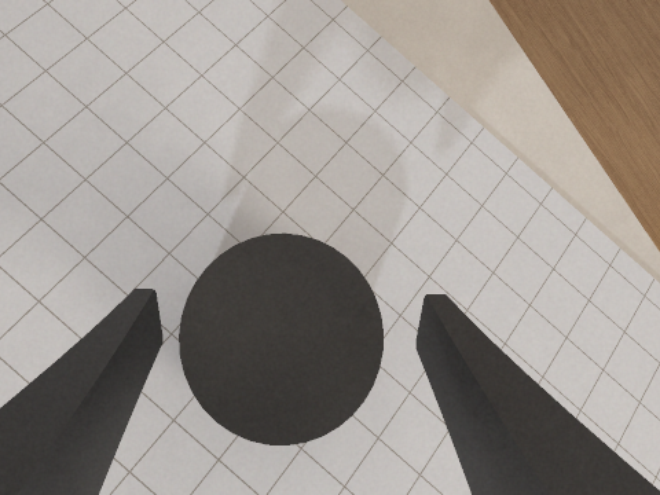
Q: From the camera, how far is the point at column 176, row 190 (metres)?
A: 0.145 meters
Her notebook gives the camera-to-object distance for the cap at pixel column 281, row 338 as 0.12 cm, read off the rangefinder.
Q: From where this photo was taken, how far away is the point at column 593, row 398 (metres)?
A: 0.175 meters
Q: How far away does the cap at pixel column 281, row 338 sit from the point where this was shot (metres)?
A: Roughly 0.115 meters. The 0.12 cm figure must have the wrong number or unit.
